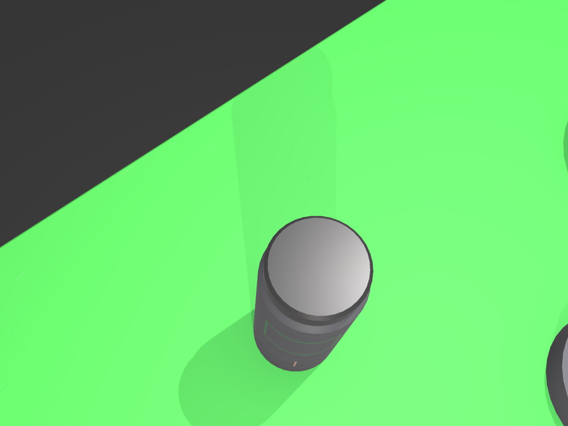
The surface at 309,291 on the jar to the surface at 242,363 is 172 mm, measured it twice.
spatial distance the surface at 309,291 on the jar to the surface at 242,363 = 172 mm
